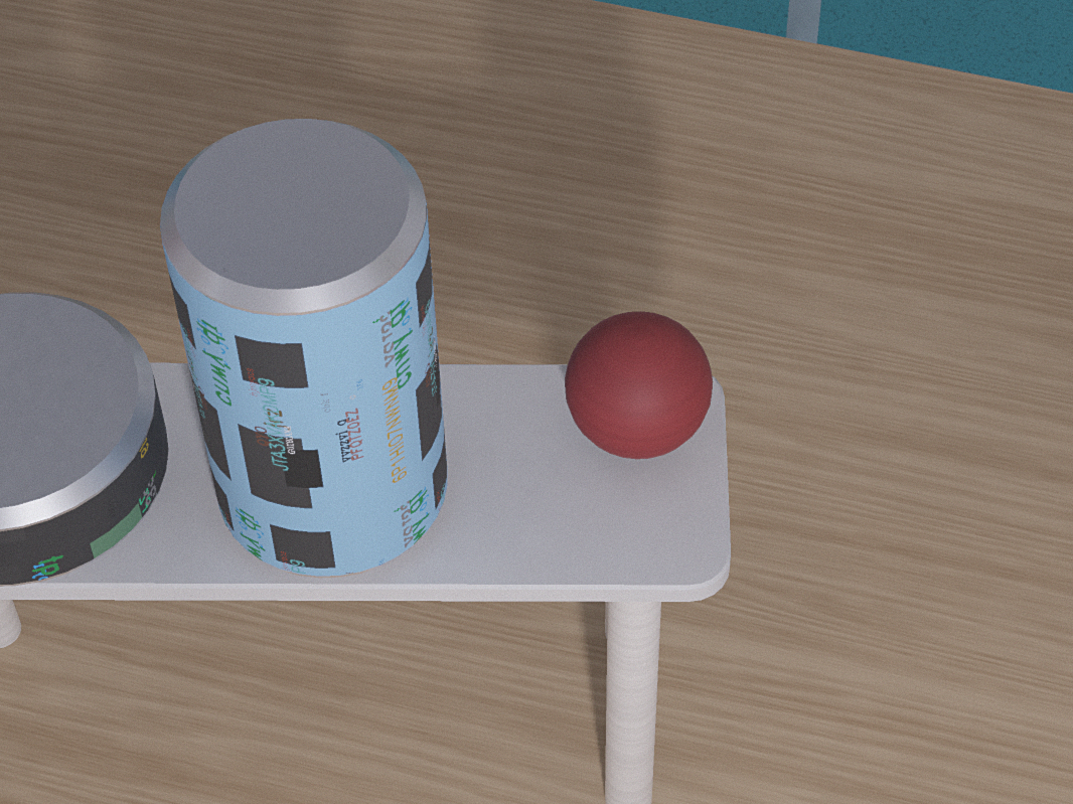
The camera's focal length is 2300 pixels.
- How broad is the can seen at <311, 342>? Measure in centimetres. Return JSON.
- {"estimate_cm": 6.4}
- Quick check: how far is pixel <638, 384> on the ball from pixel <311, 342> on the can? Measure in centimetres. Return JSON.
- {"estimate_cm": 11.4}
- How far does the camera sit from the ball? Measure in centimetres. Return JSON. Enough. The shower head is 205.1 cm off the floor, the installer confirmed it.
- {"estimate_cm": 64.4}
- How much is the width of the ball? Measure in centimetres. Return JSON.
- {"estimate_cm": 4.2}
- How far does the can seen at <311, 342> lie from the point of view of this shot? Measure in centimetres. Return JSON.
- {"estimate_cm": 56.3}
